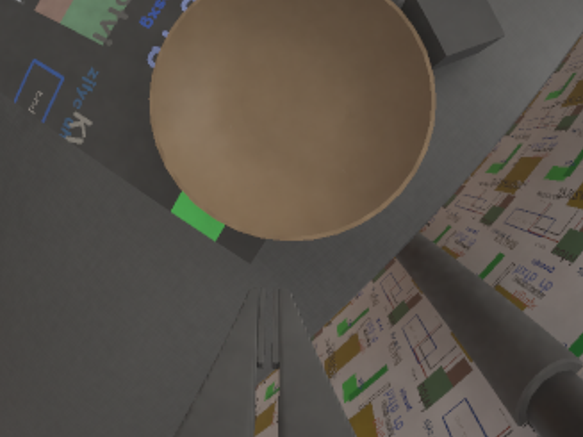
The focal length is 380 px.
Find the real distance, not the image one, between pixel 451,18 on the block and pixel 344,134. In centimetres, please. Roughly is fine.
11 centimetres
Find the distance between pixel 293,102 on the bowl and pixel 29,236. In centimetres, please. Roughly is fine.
28 centimetres
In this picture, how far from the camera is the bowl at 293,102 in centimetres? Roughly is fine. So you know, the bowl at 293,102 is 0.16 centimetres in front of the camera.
0.16 centimetres can't be right. It looks like about 28 centimetres.
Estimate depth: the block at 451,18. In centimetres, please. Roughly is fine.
21 centimetres
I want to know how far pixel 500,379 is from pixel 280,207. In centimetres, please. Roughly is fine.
29 centimetres
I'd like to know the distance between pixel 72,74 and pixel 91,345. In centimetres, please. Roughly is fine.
26 centimetres
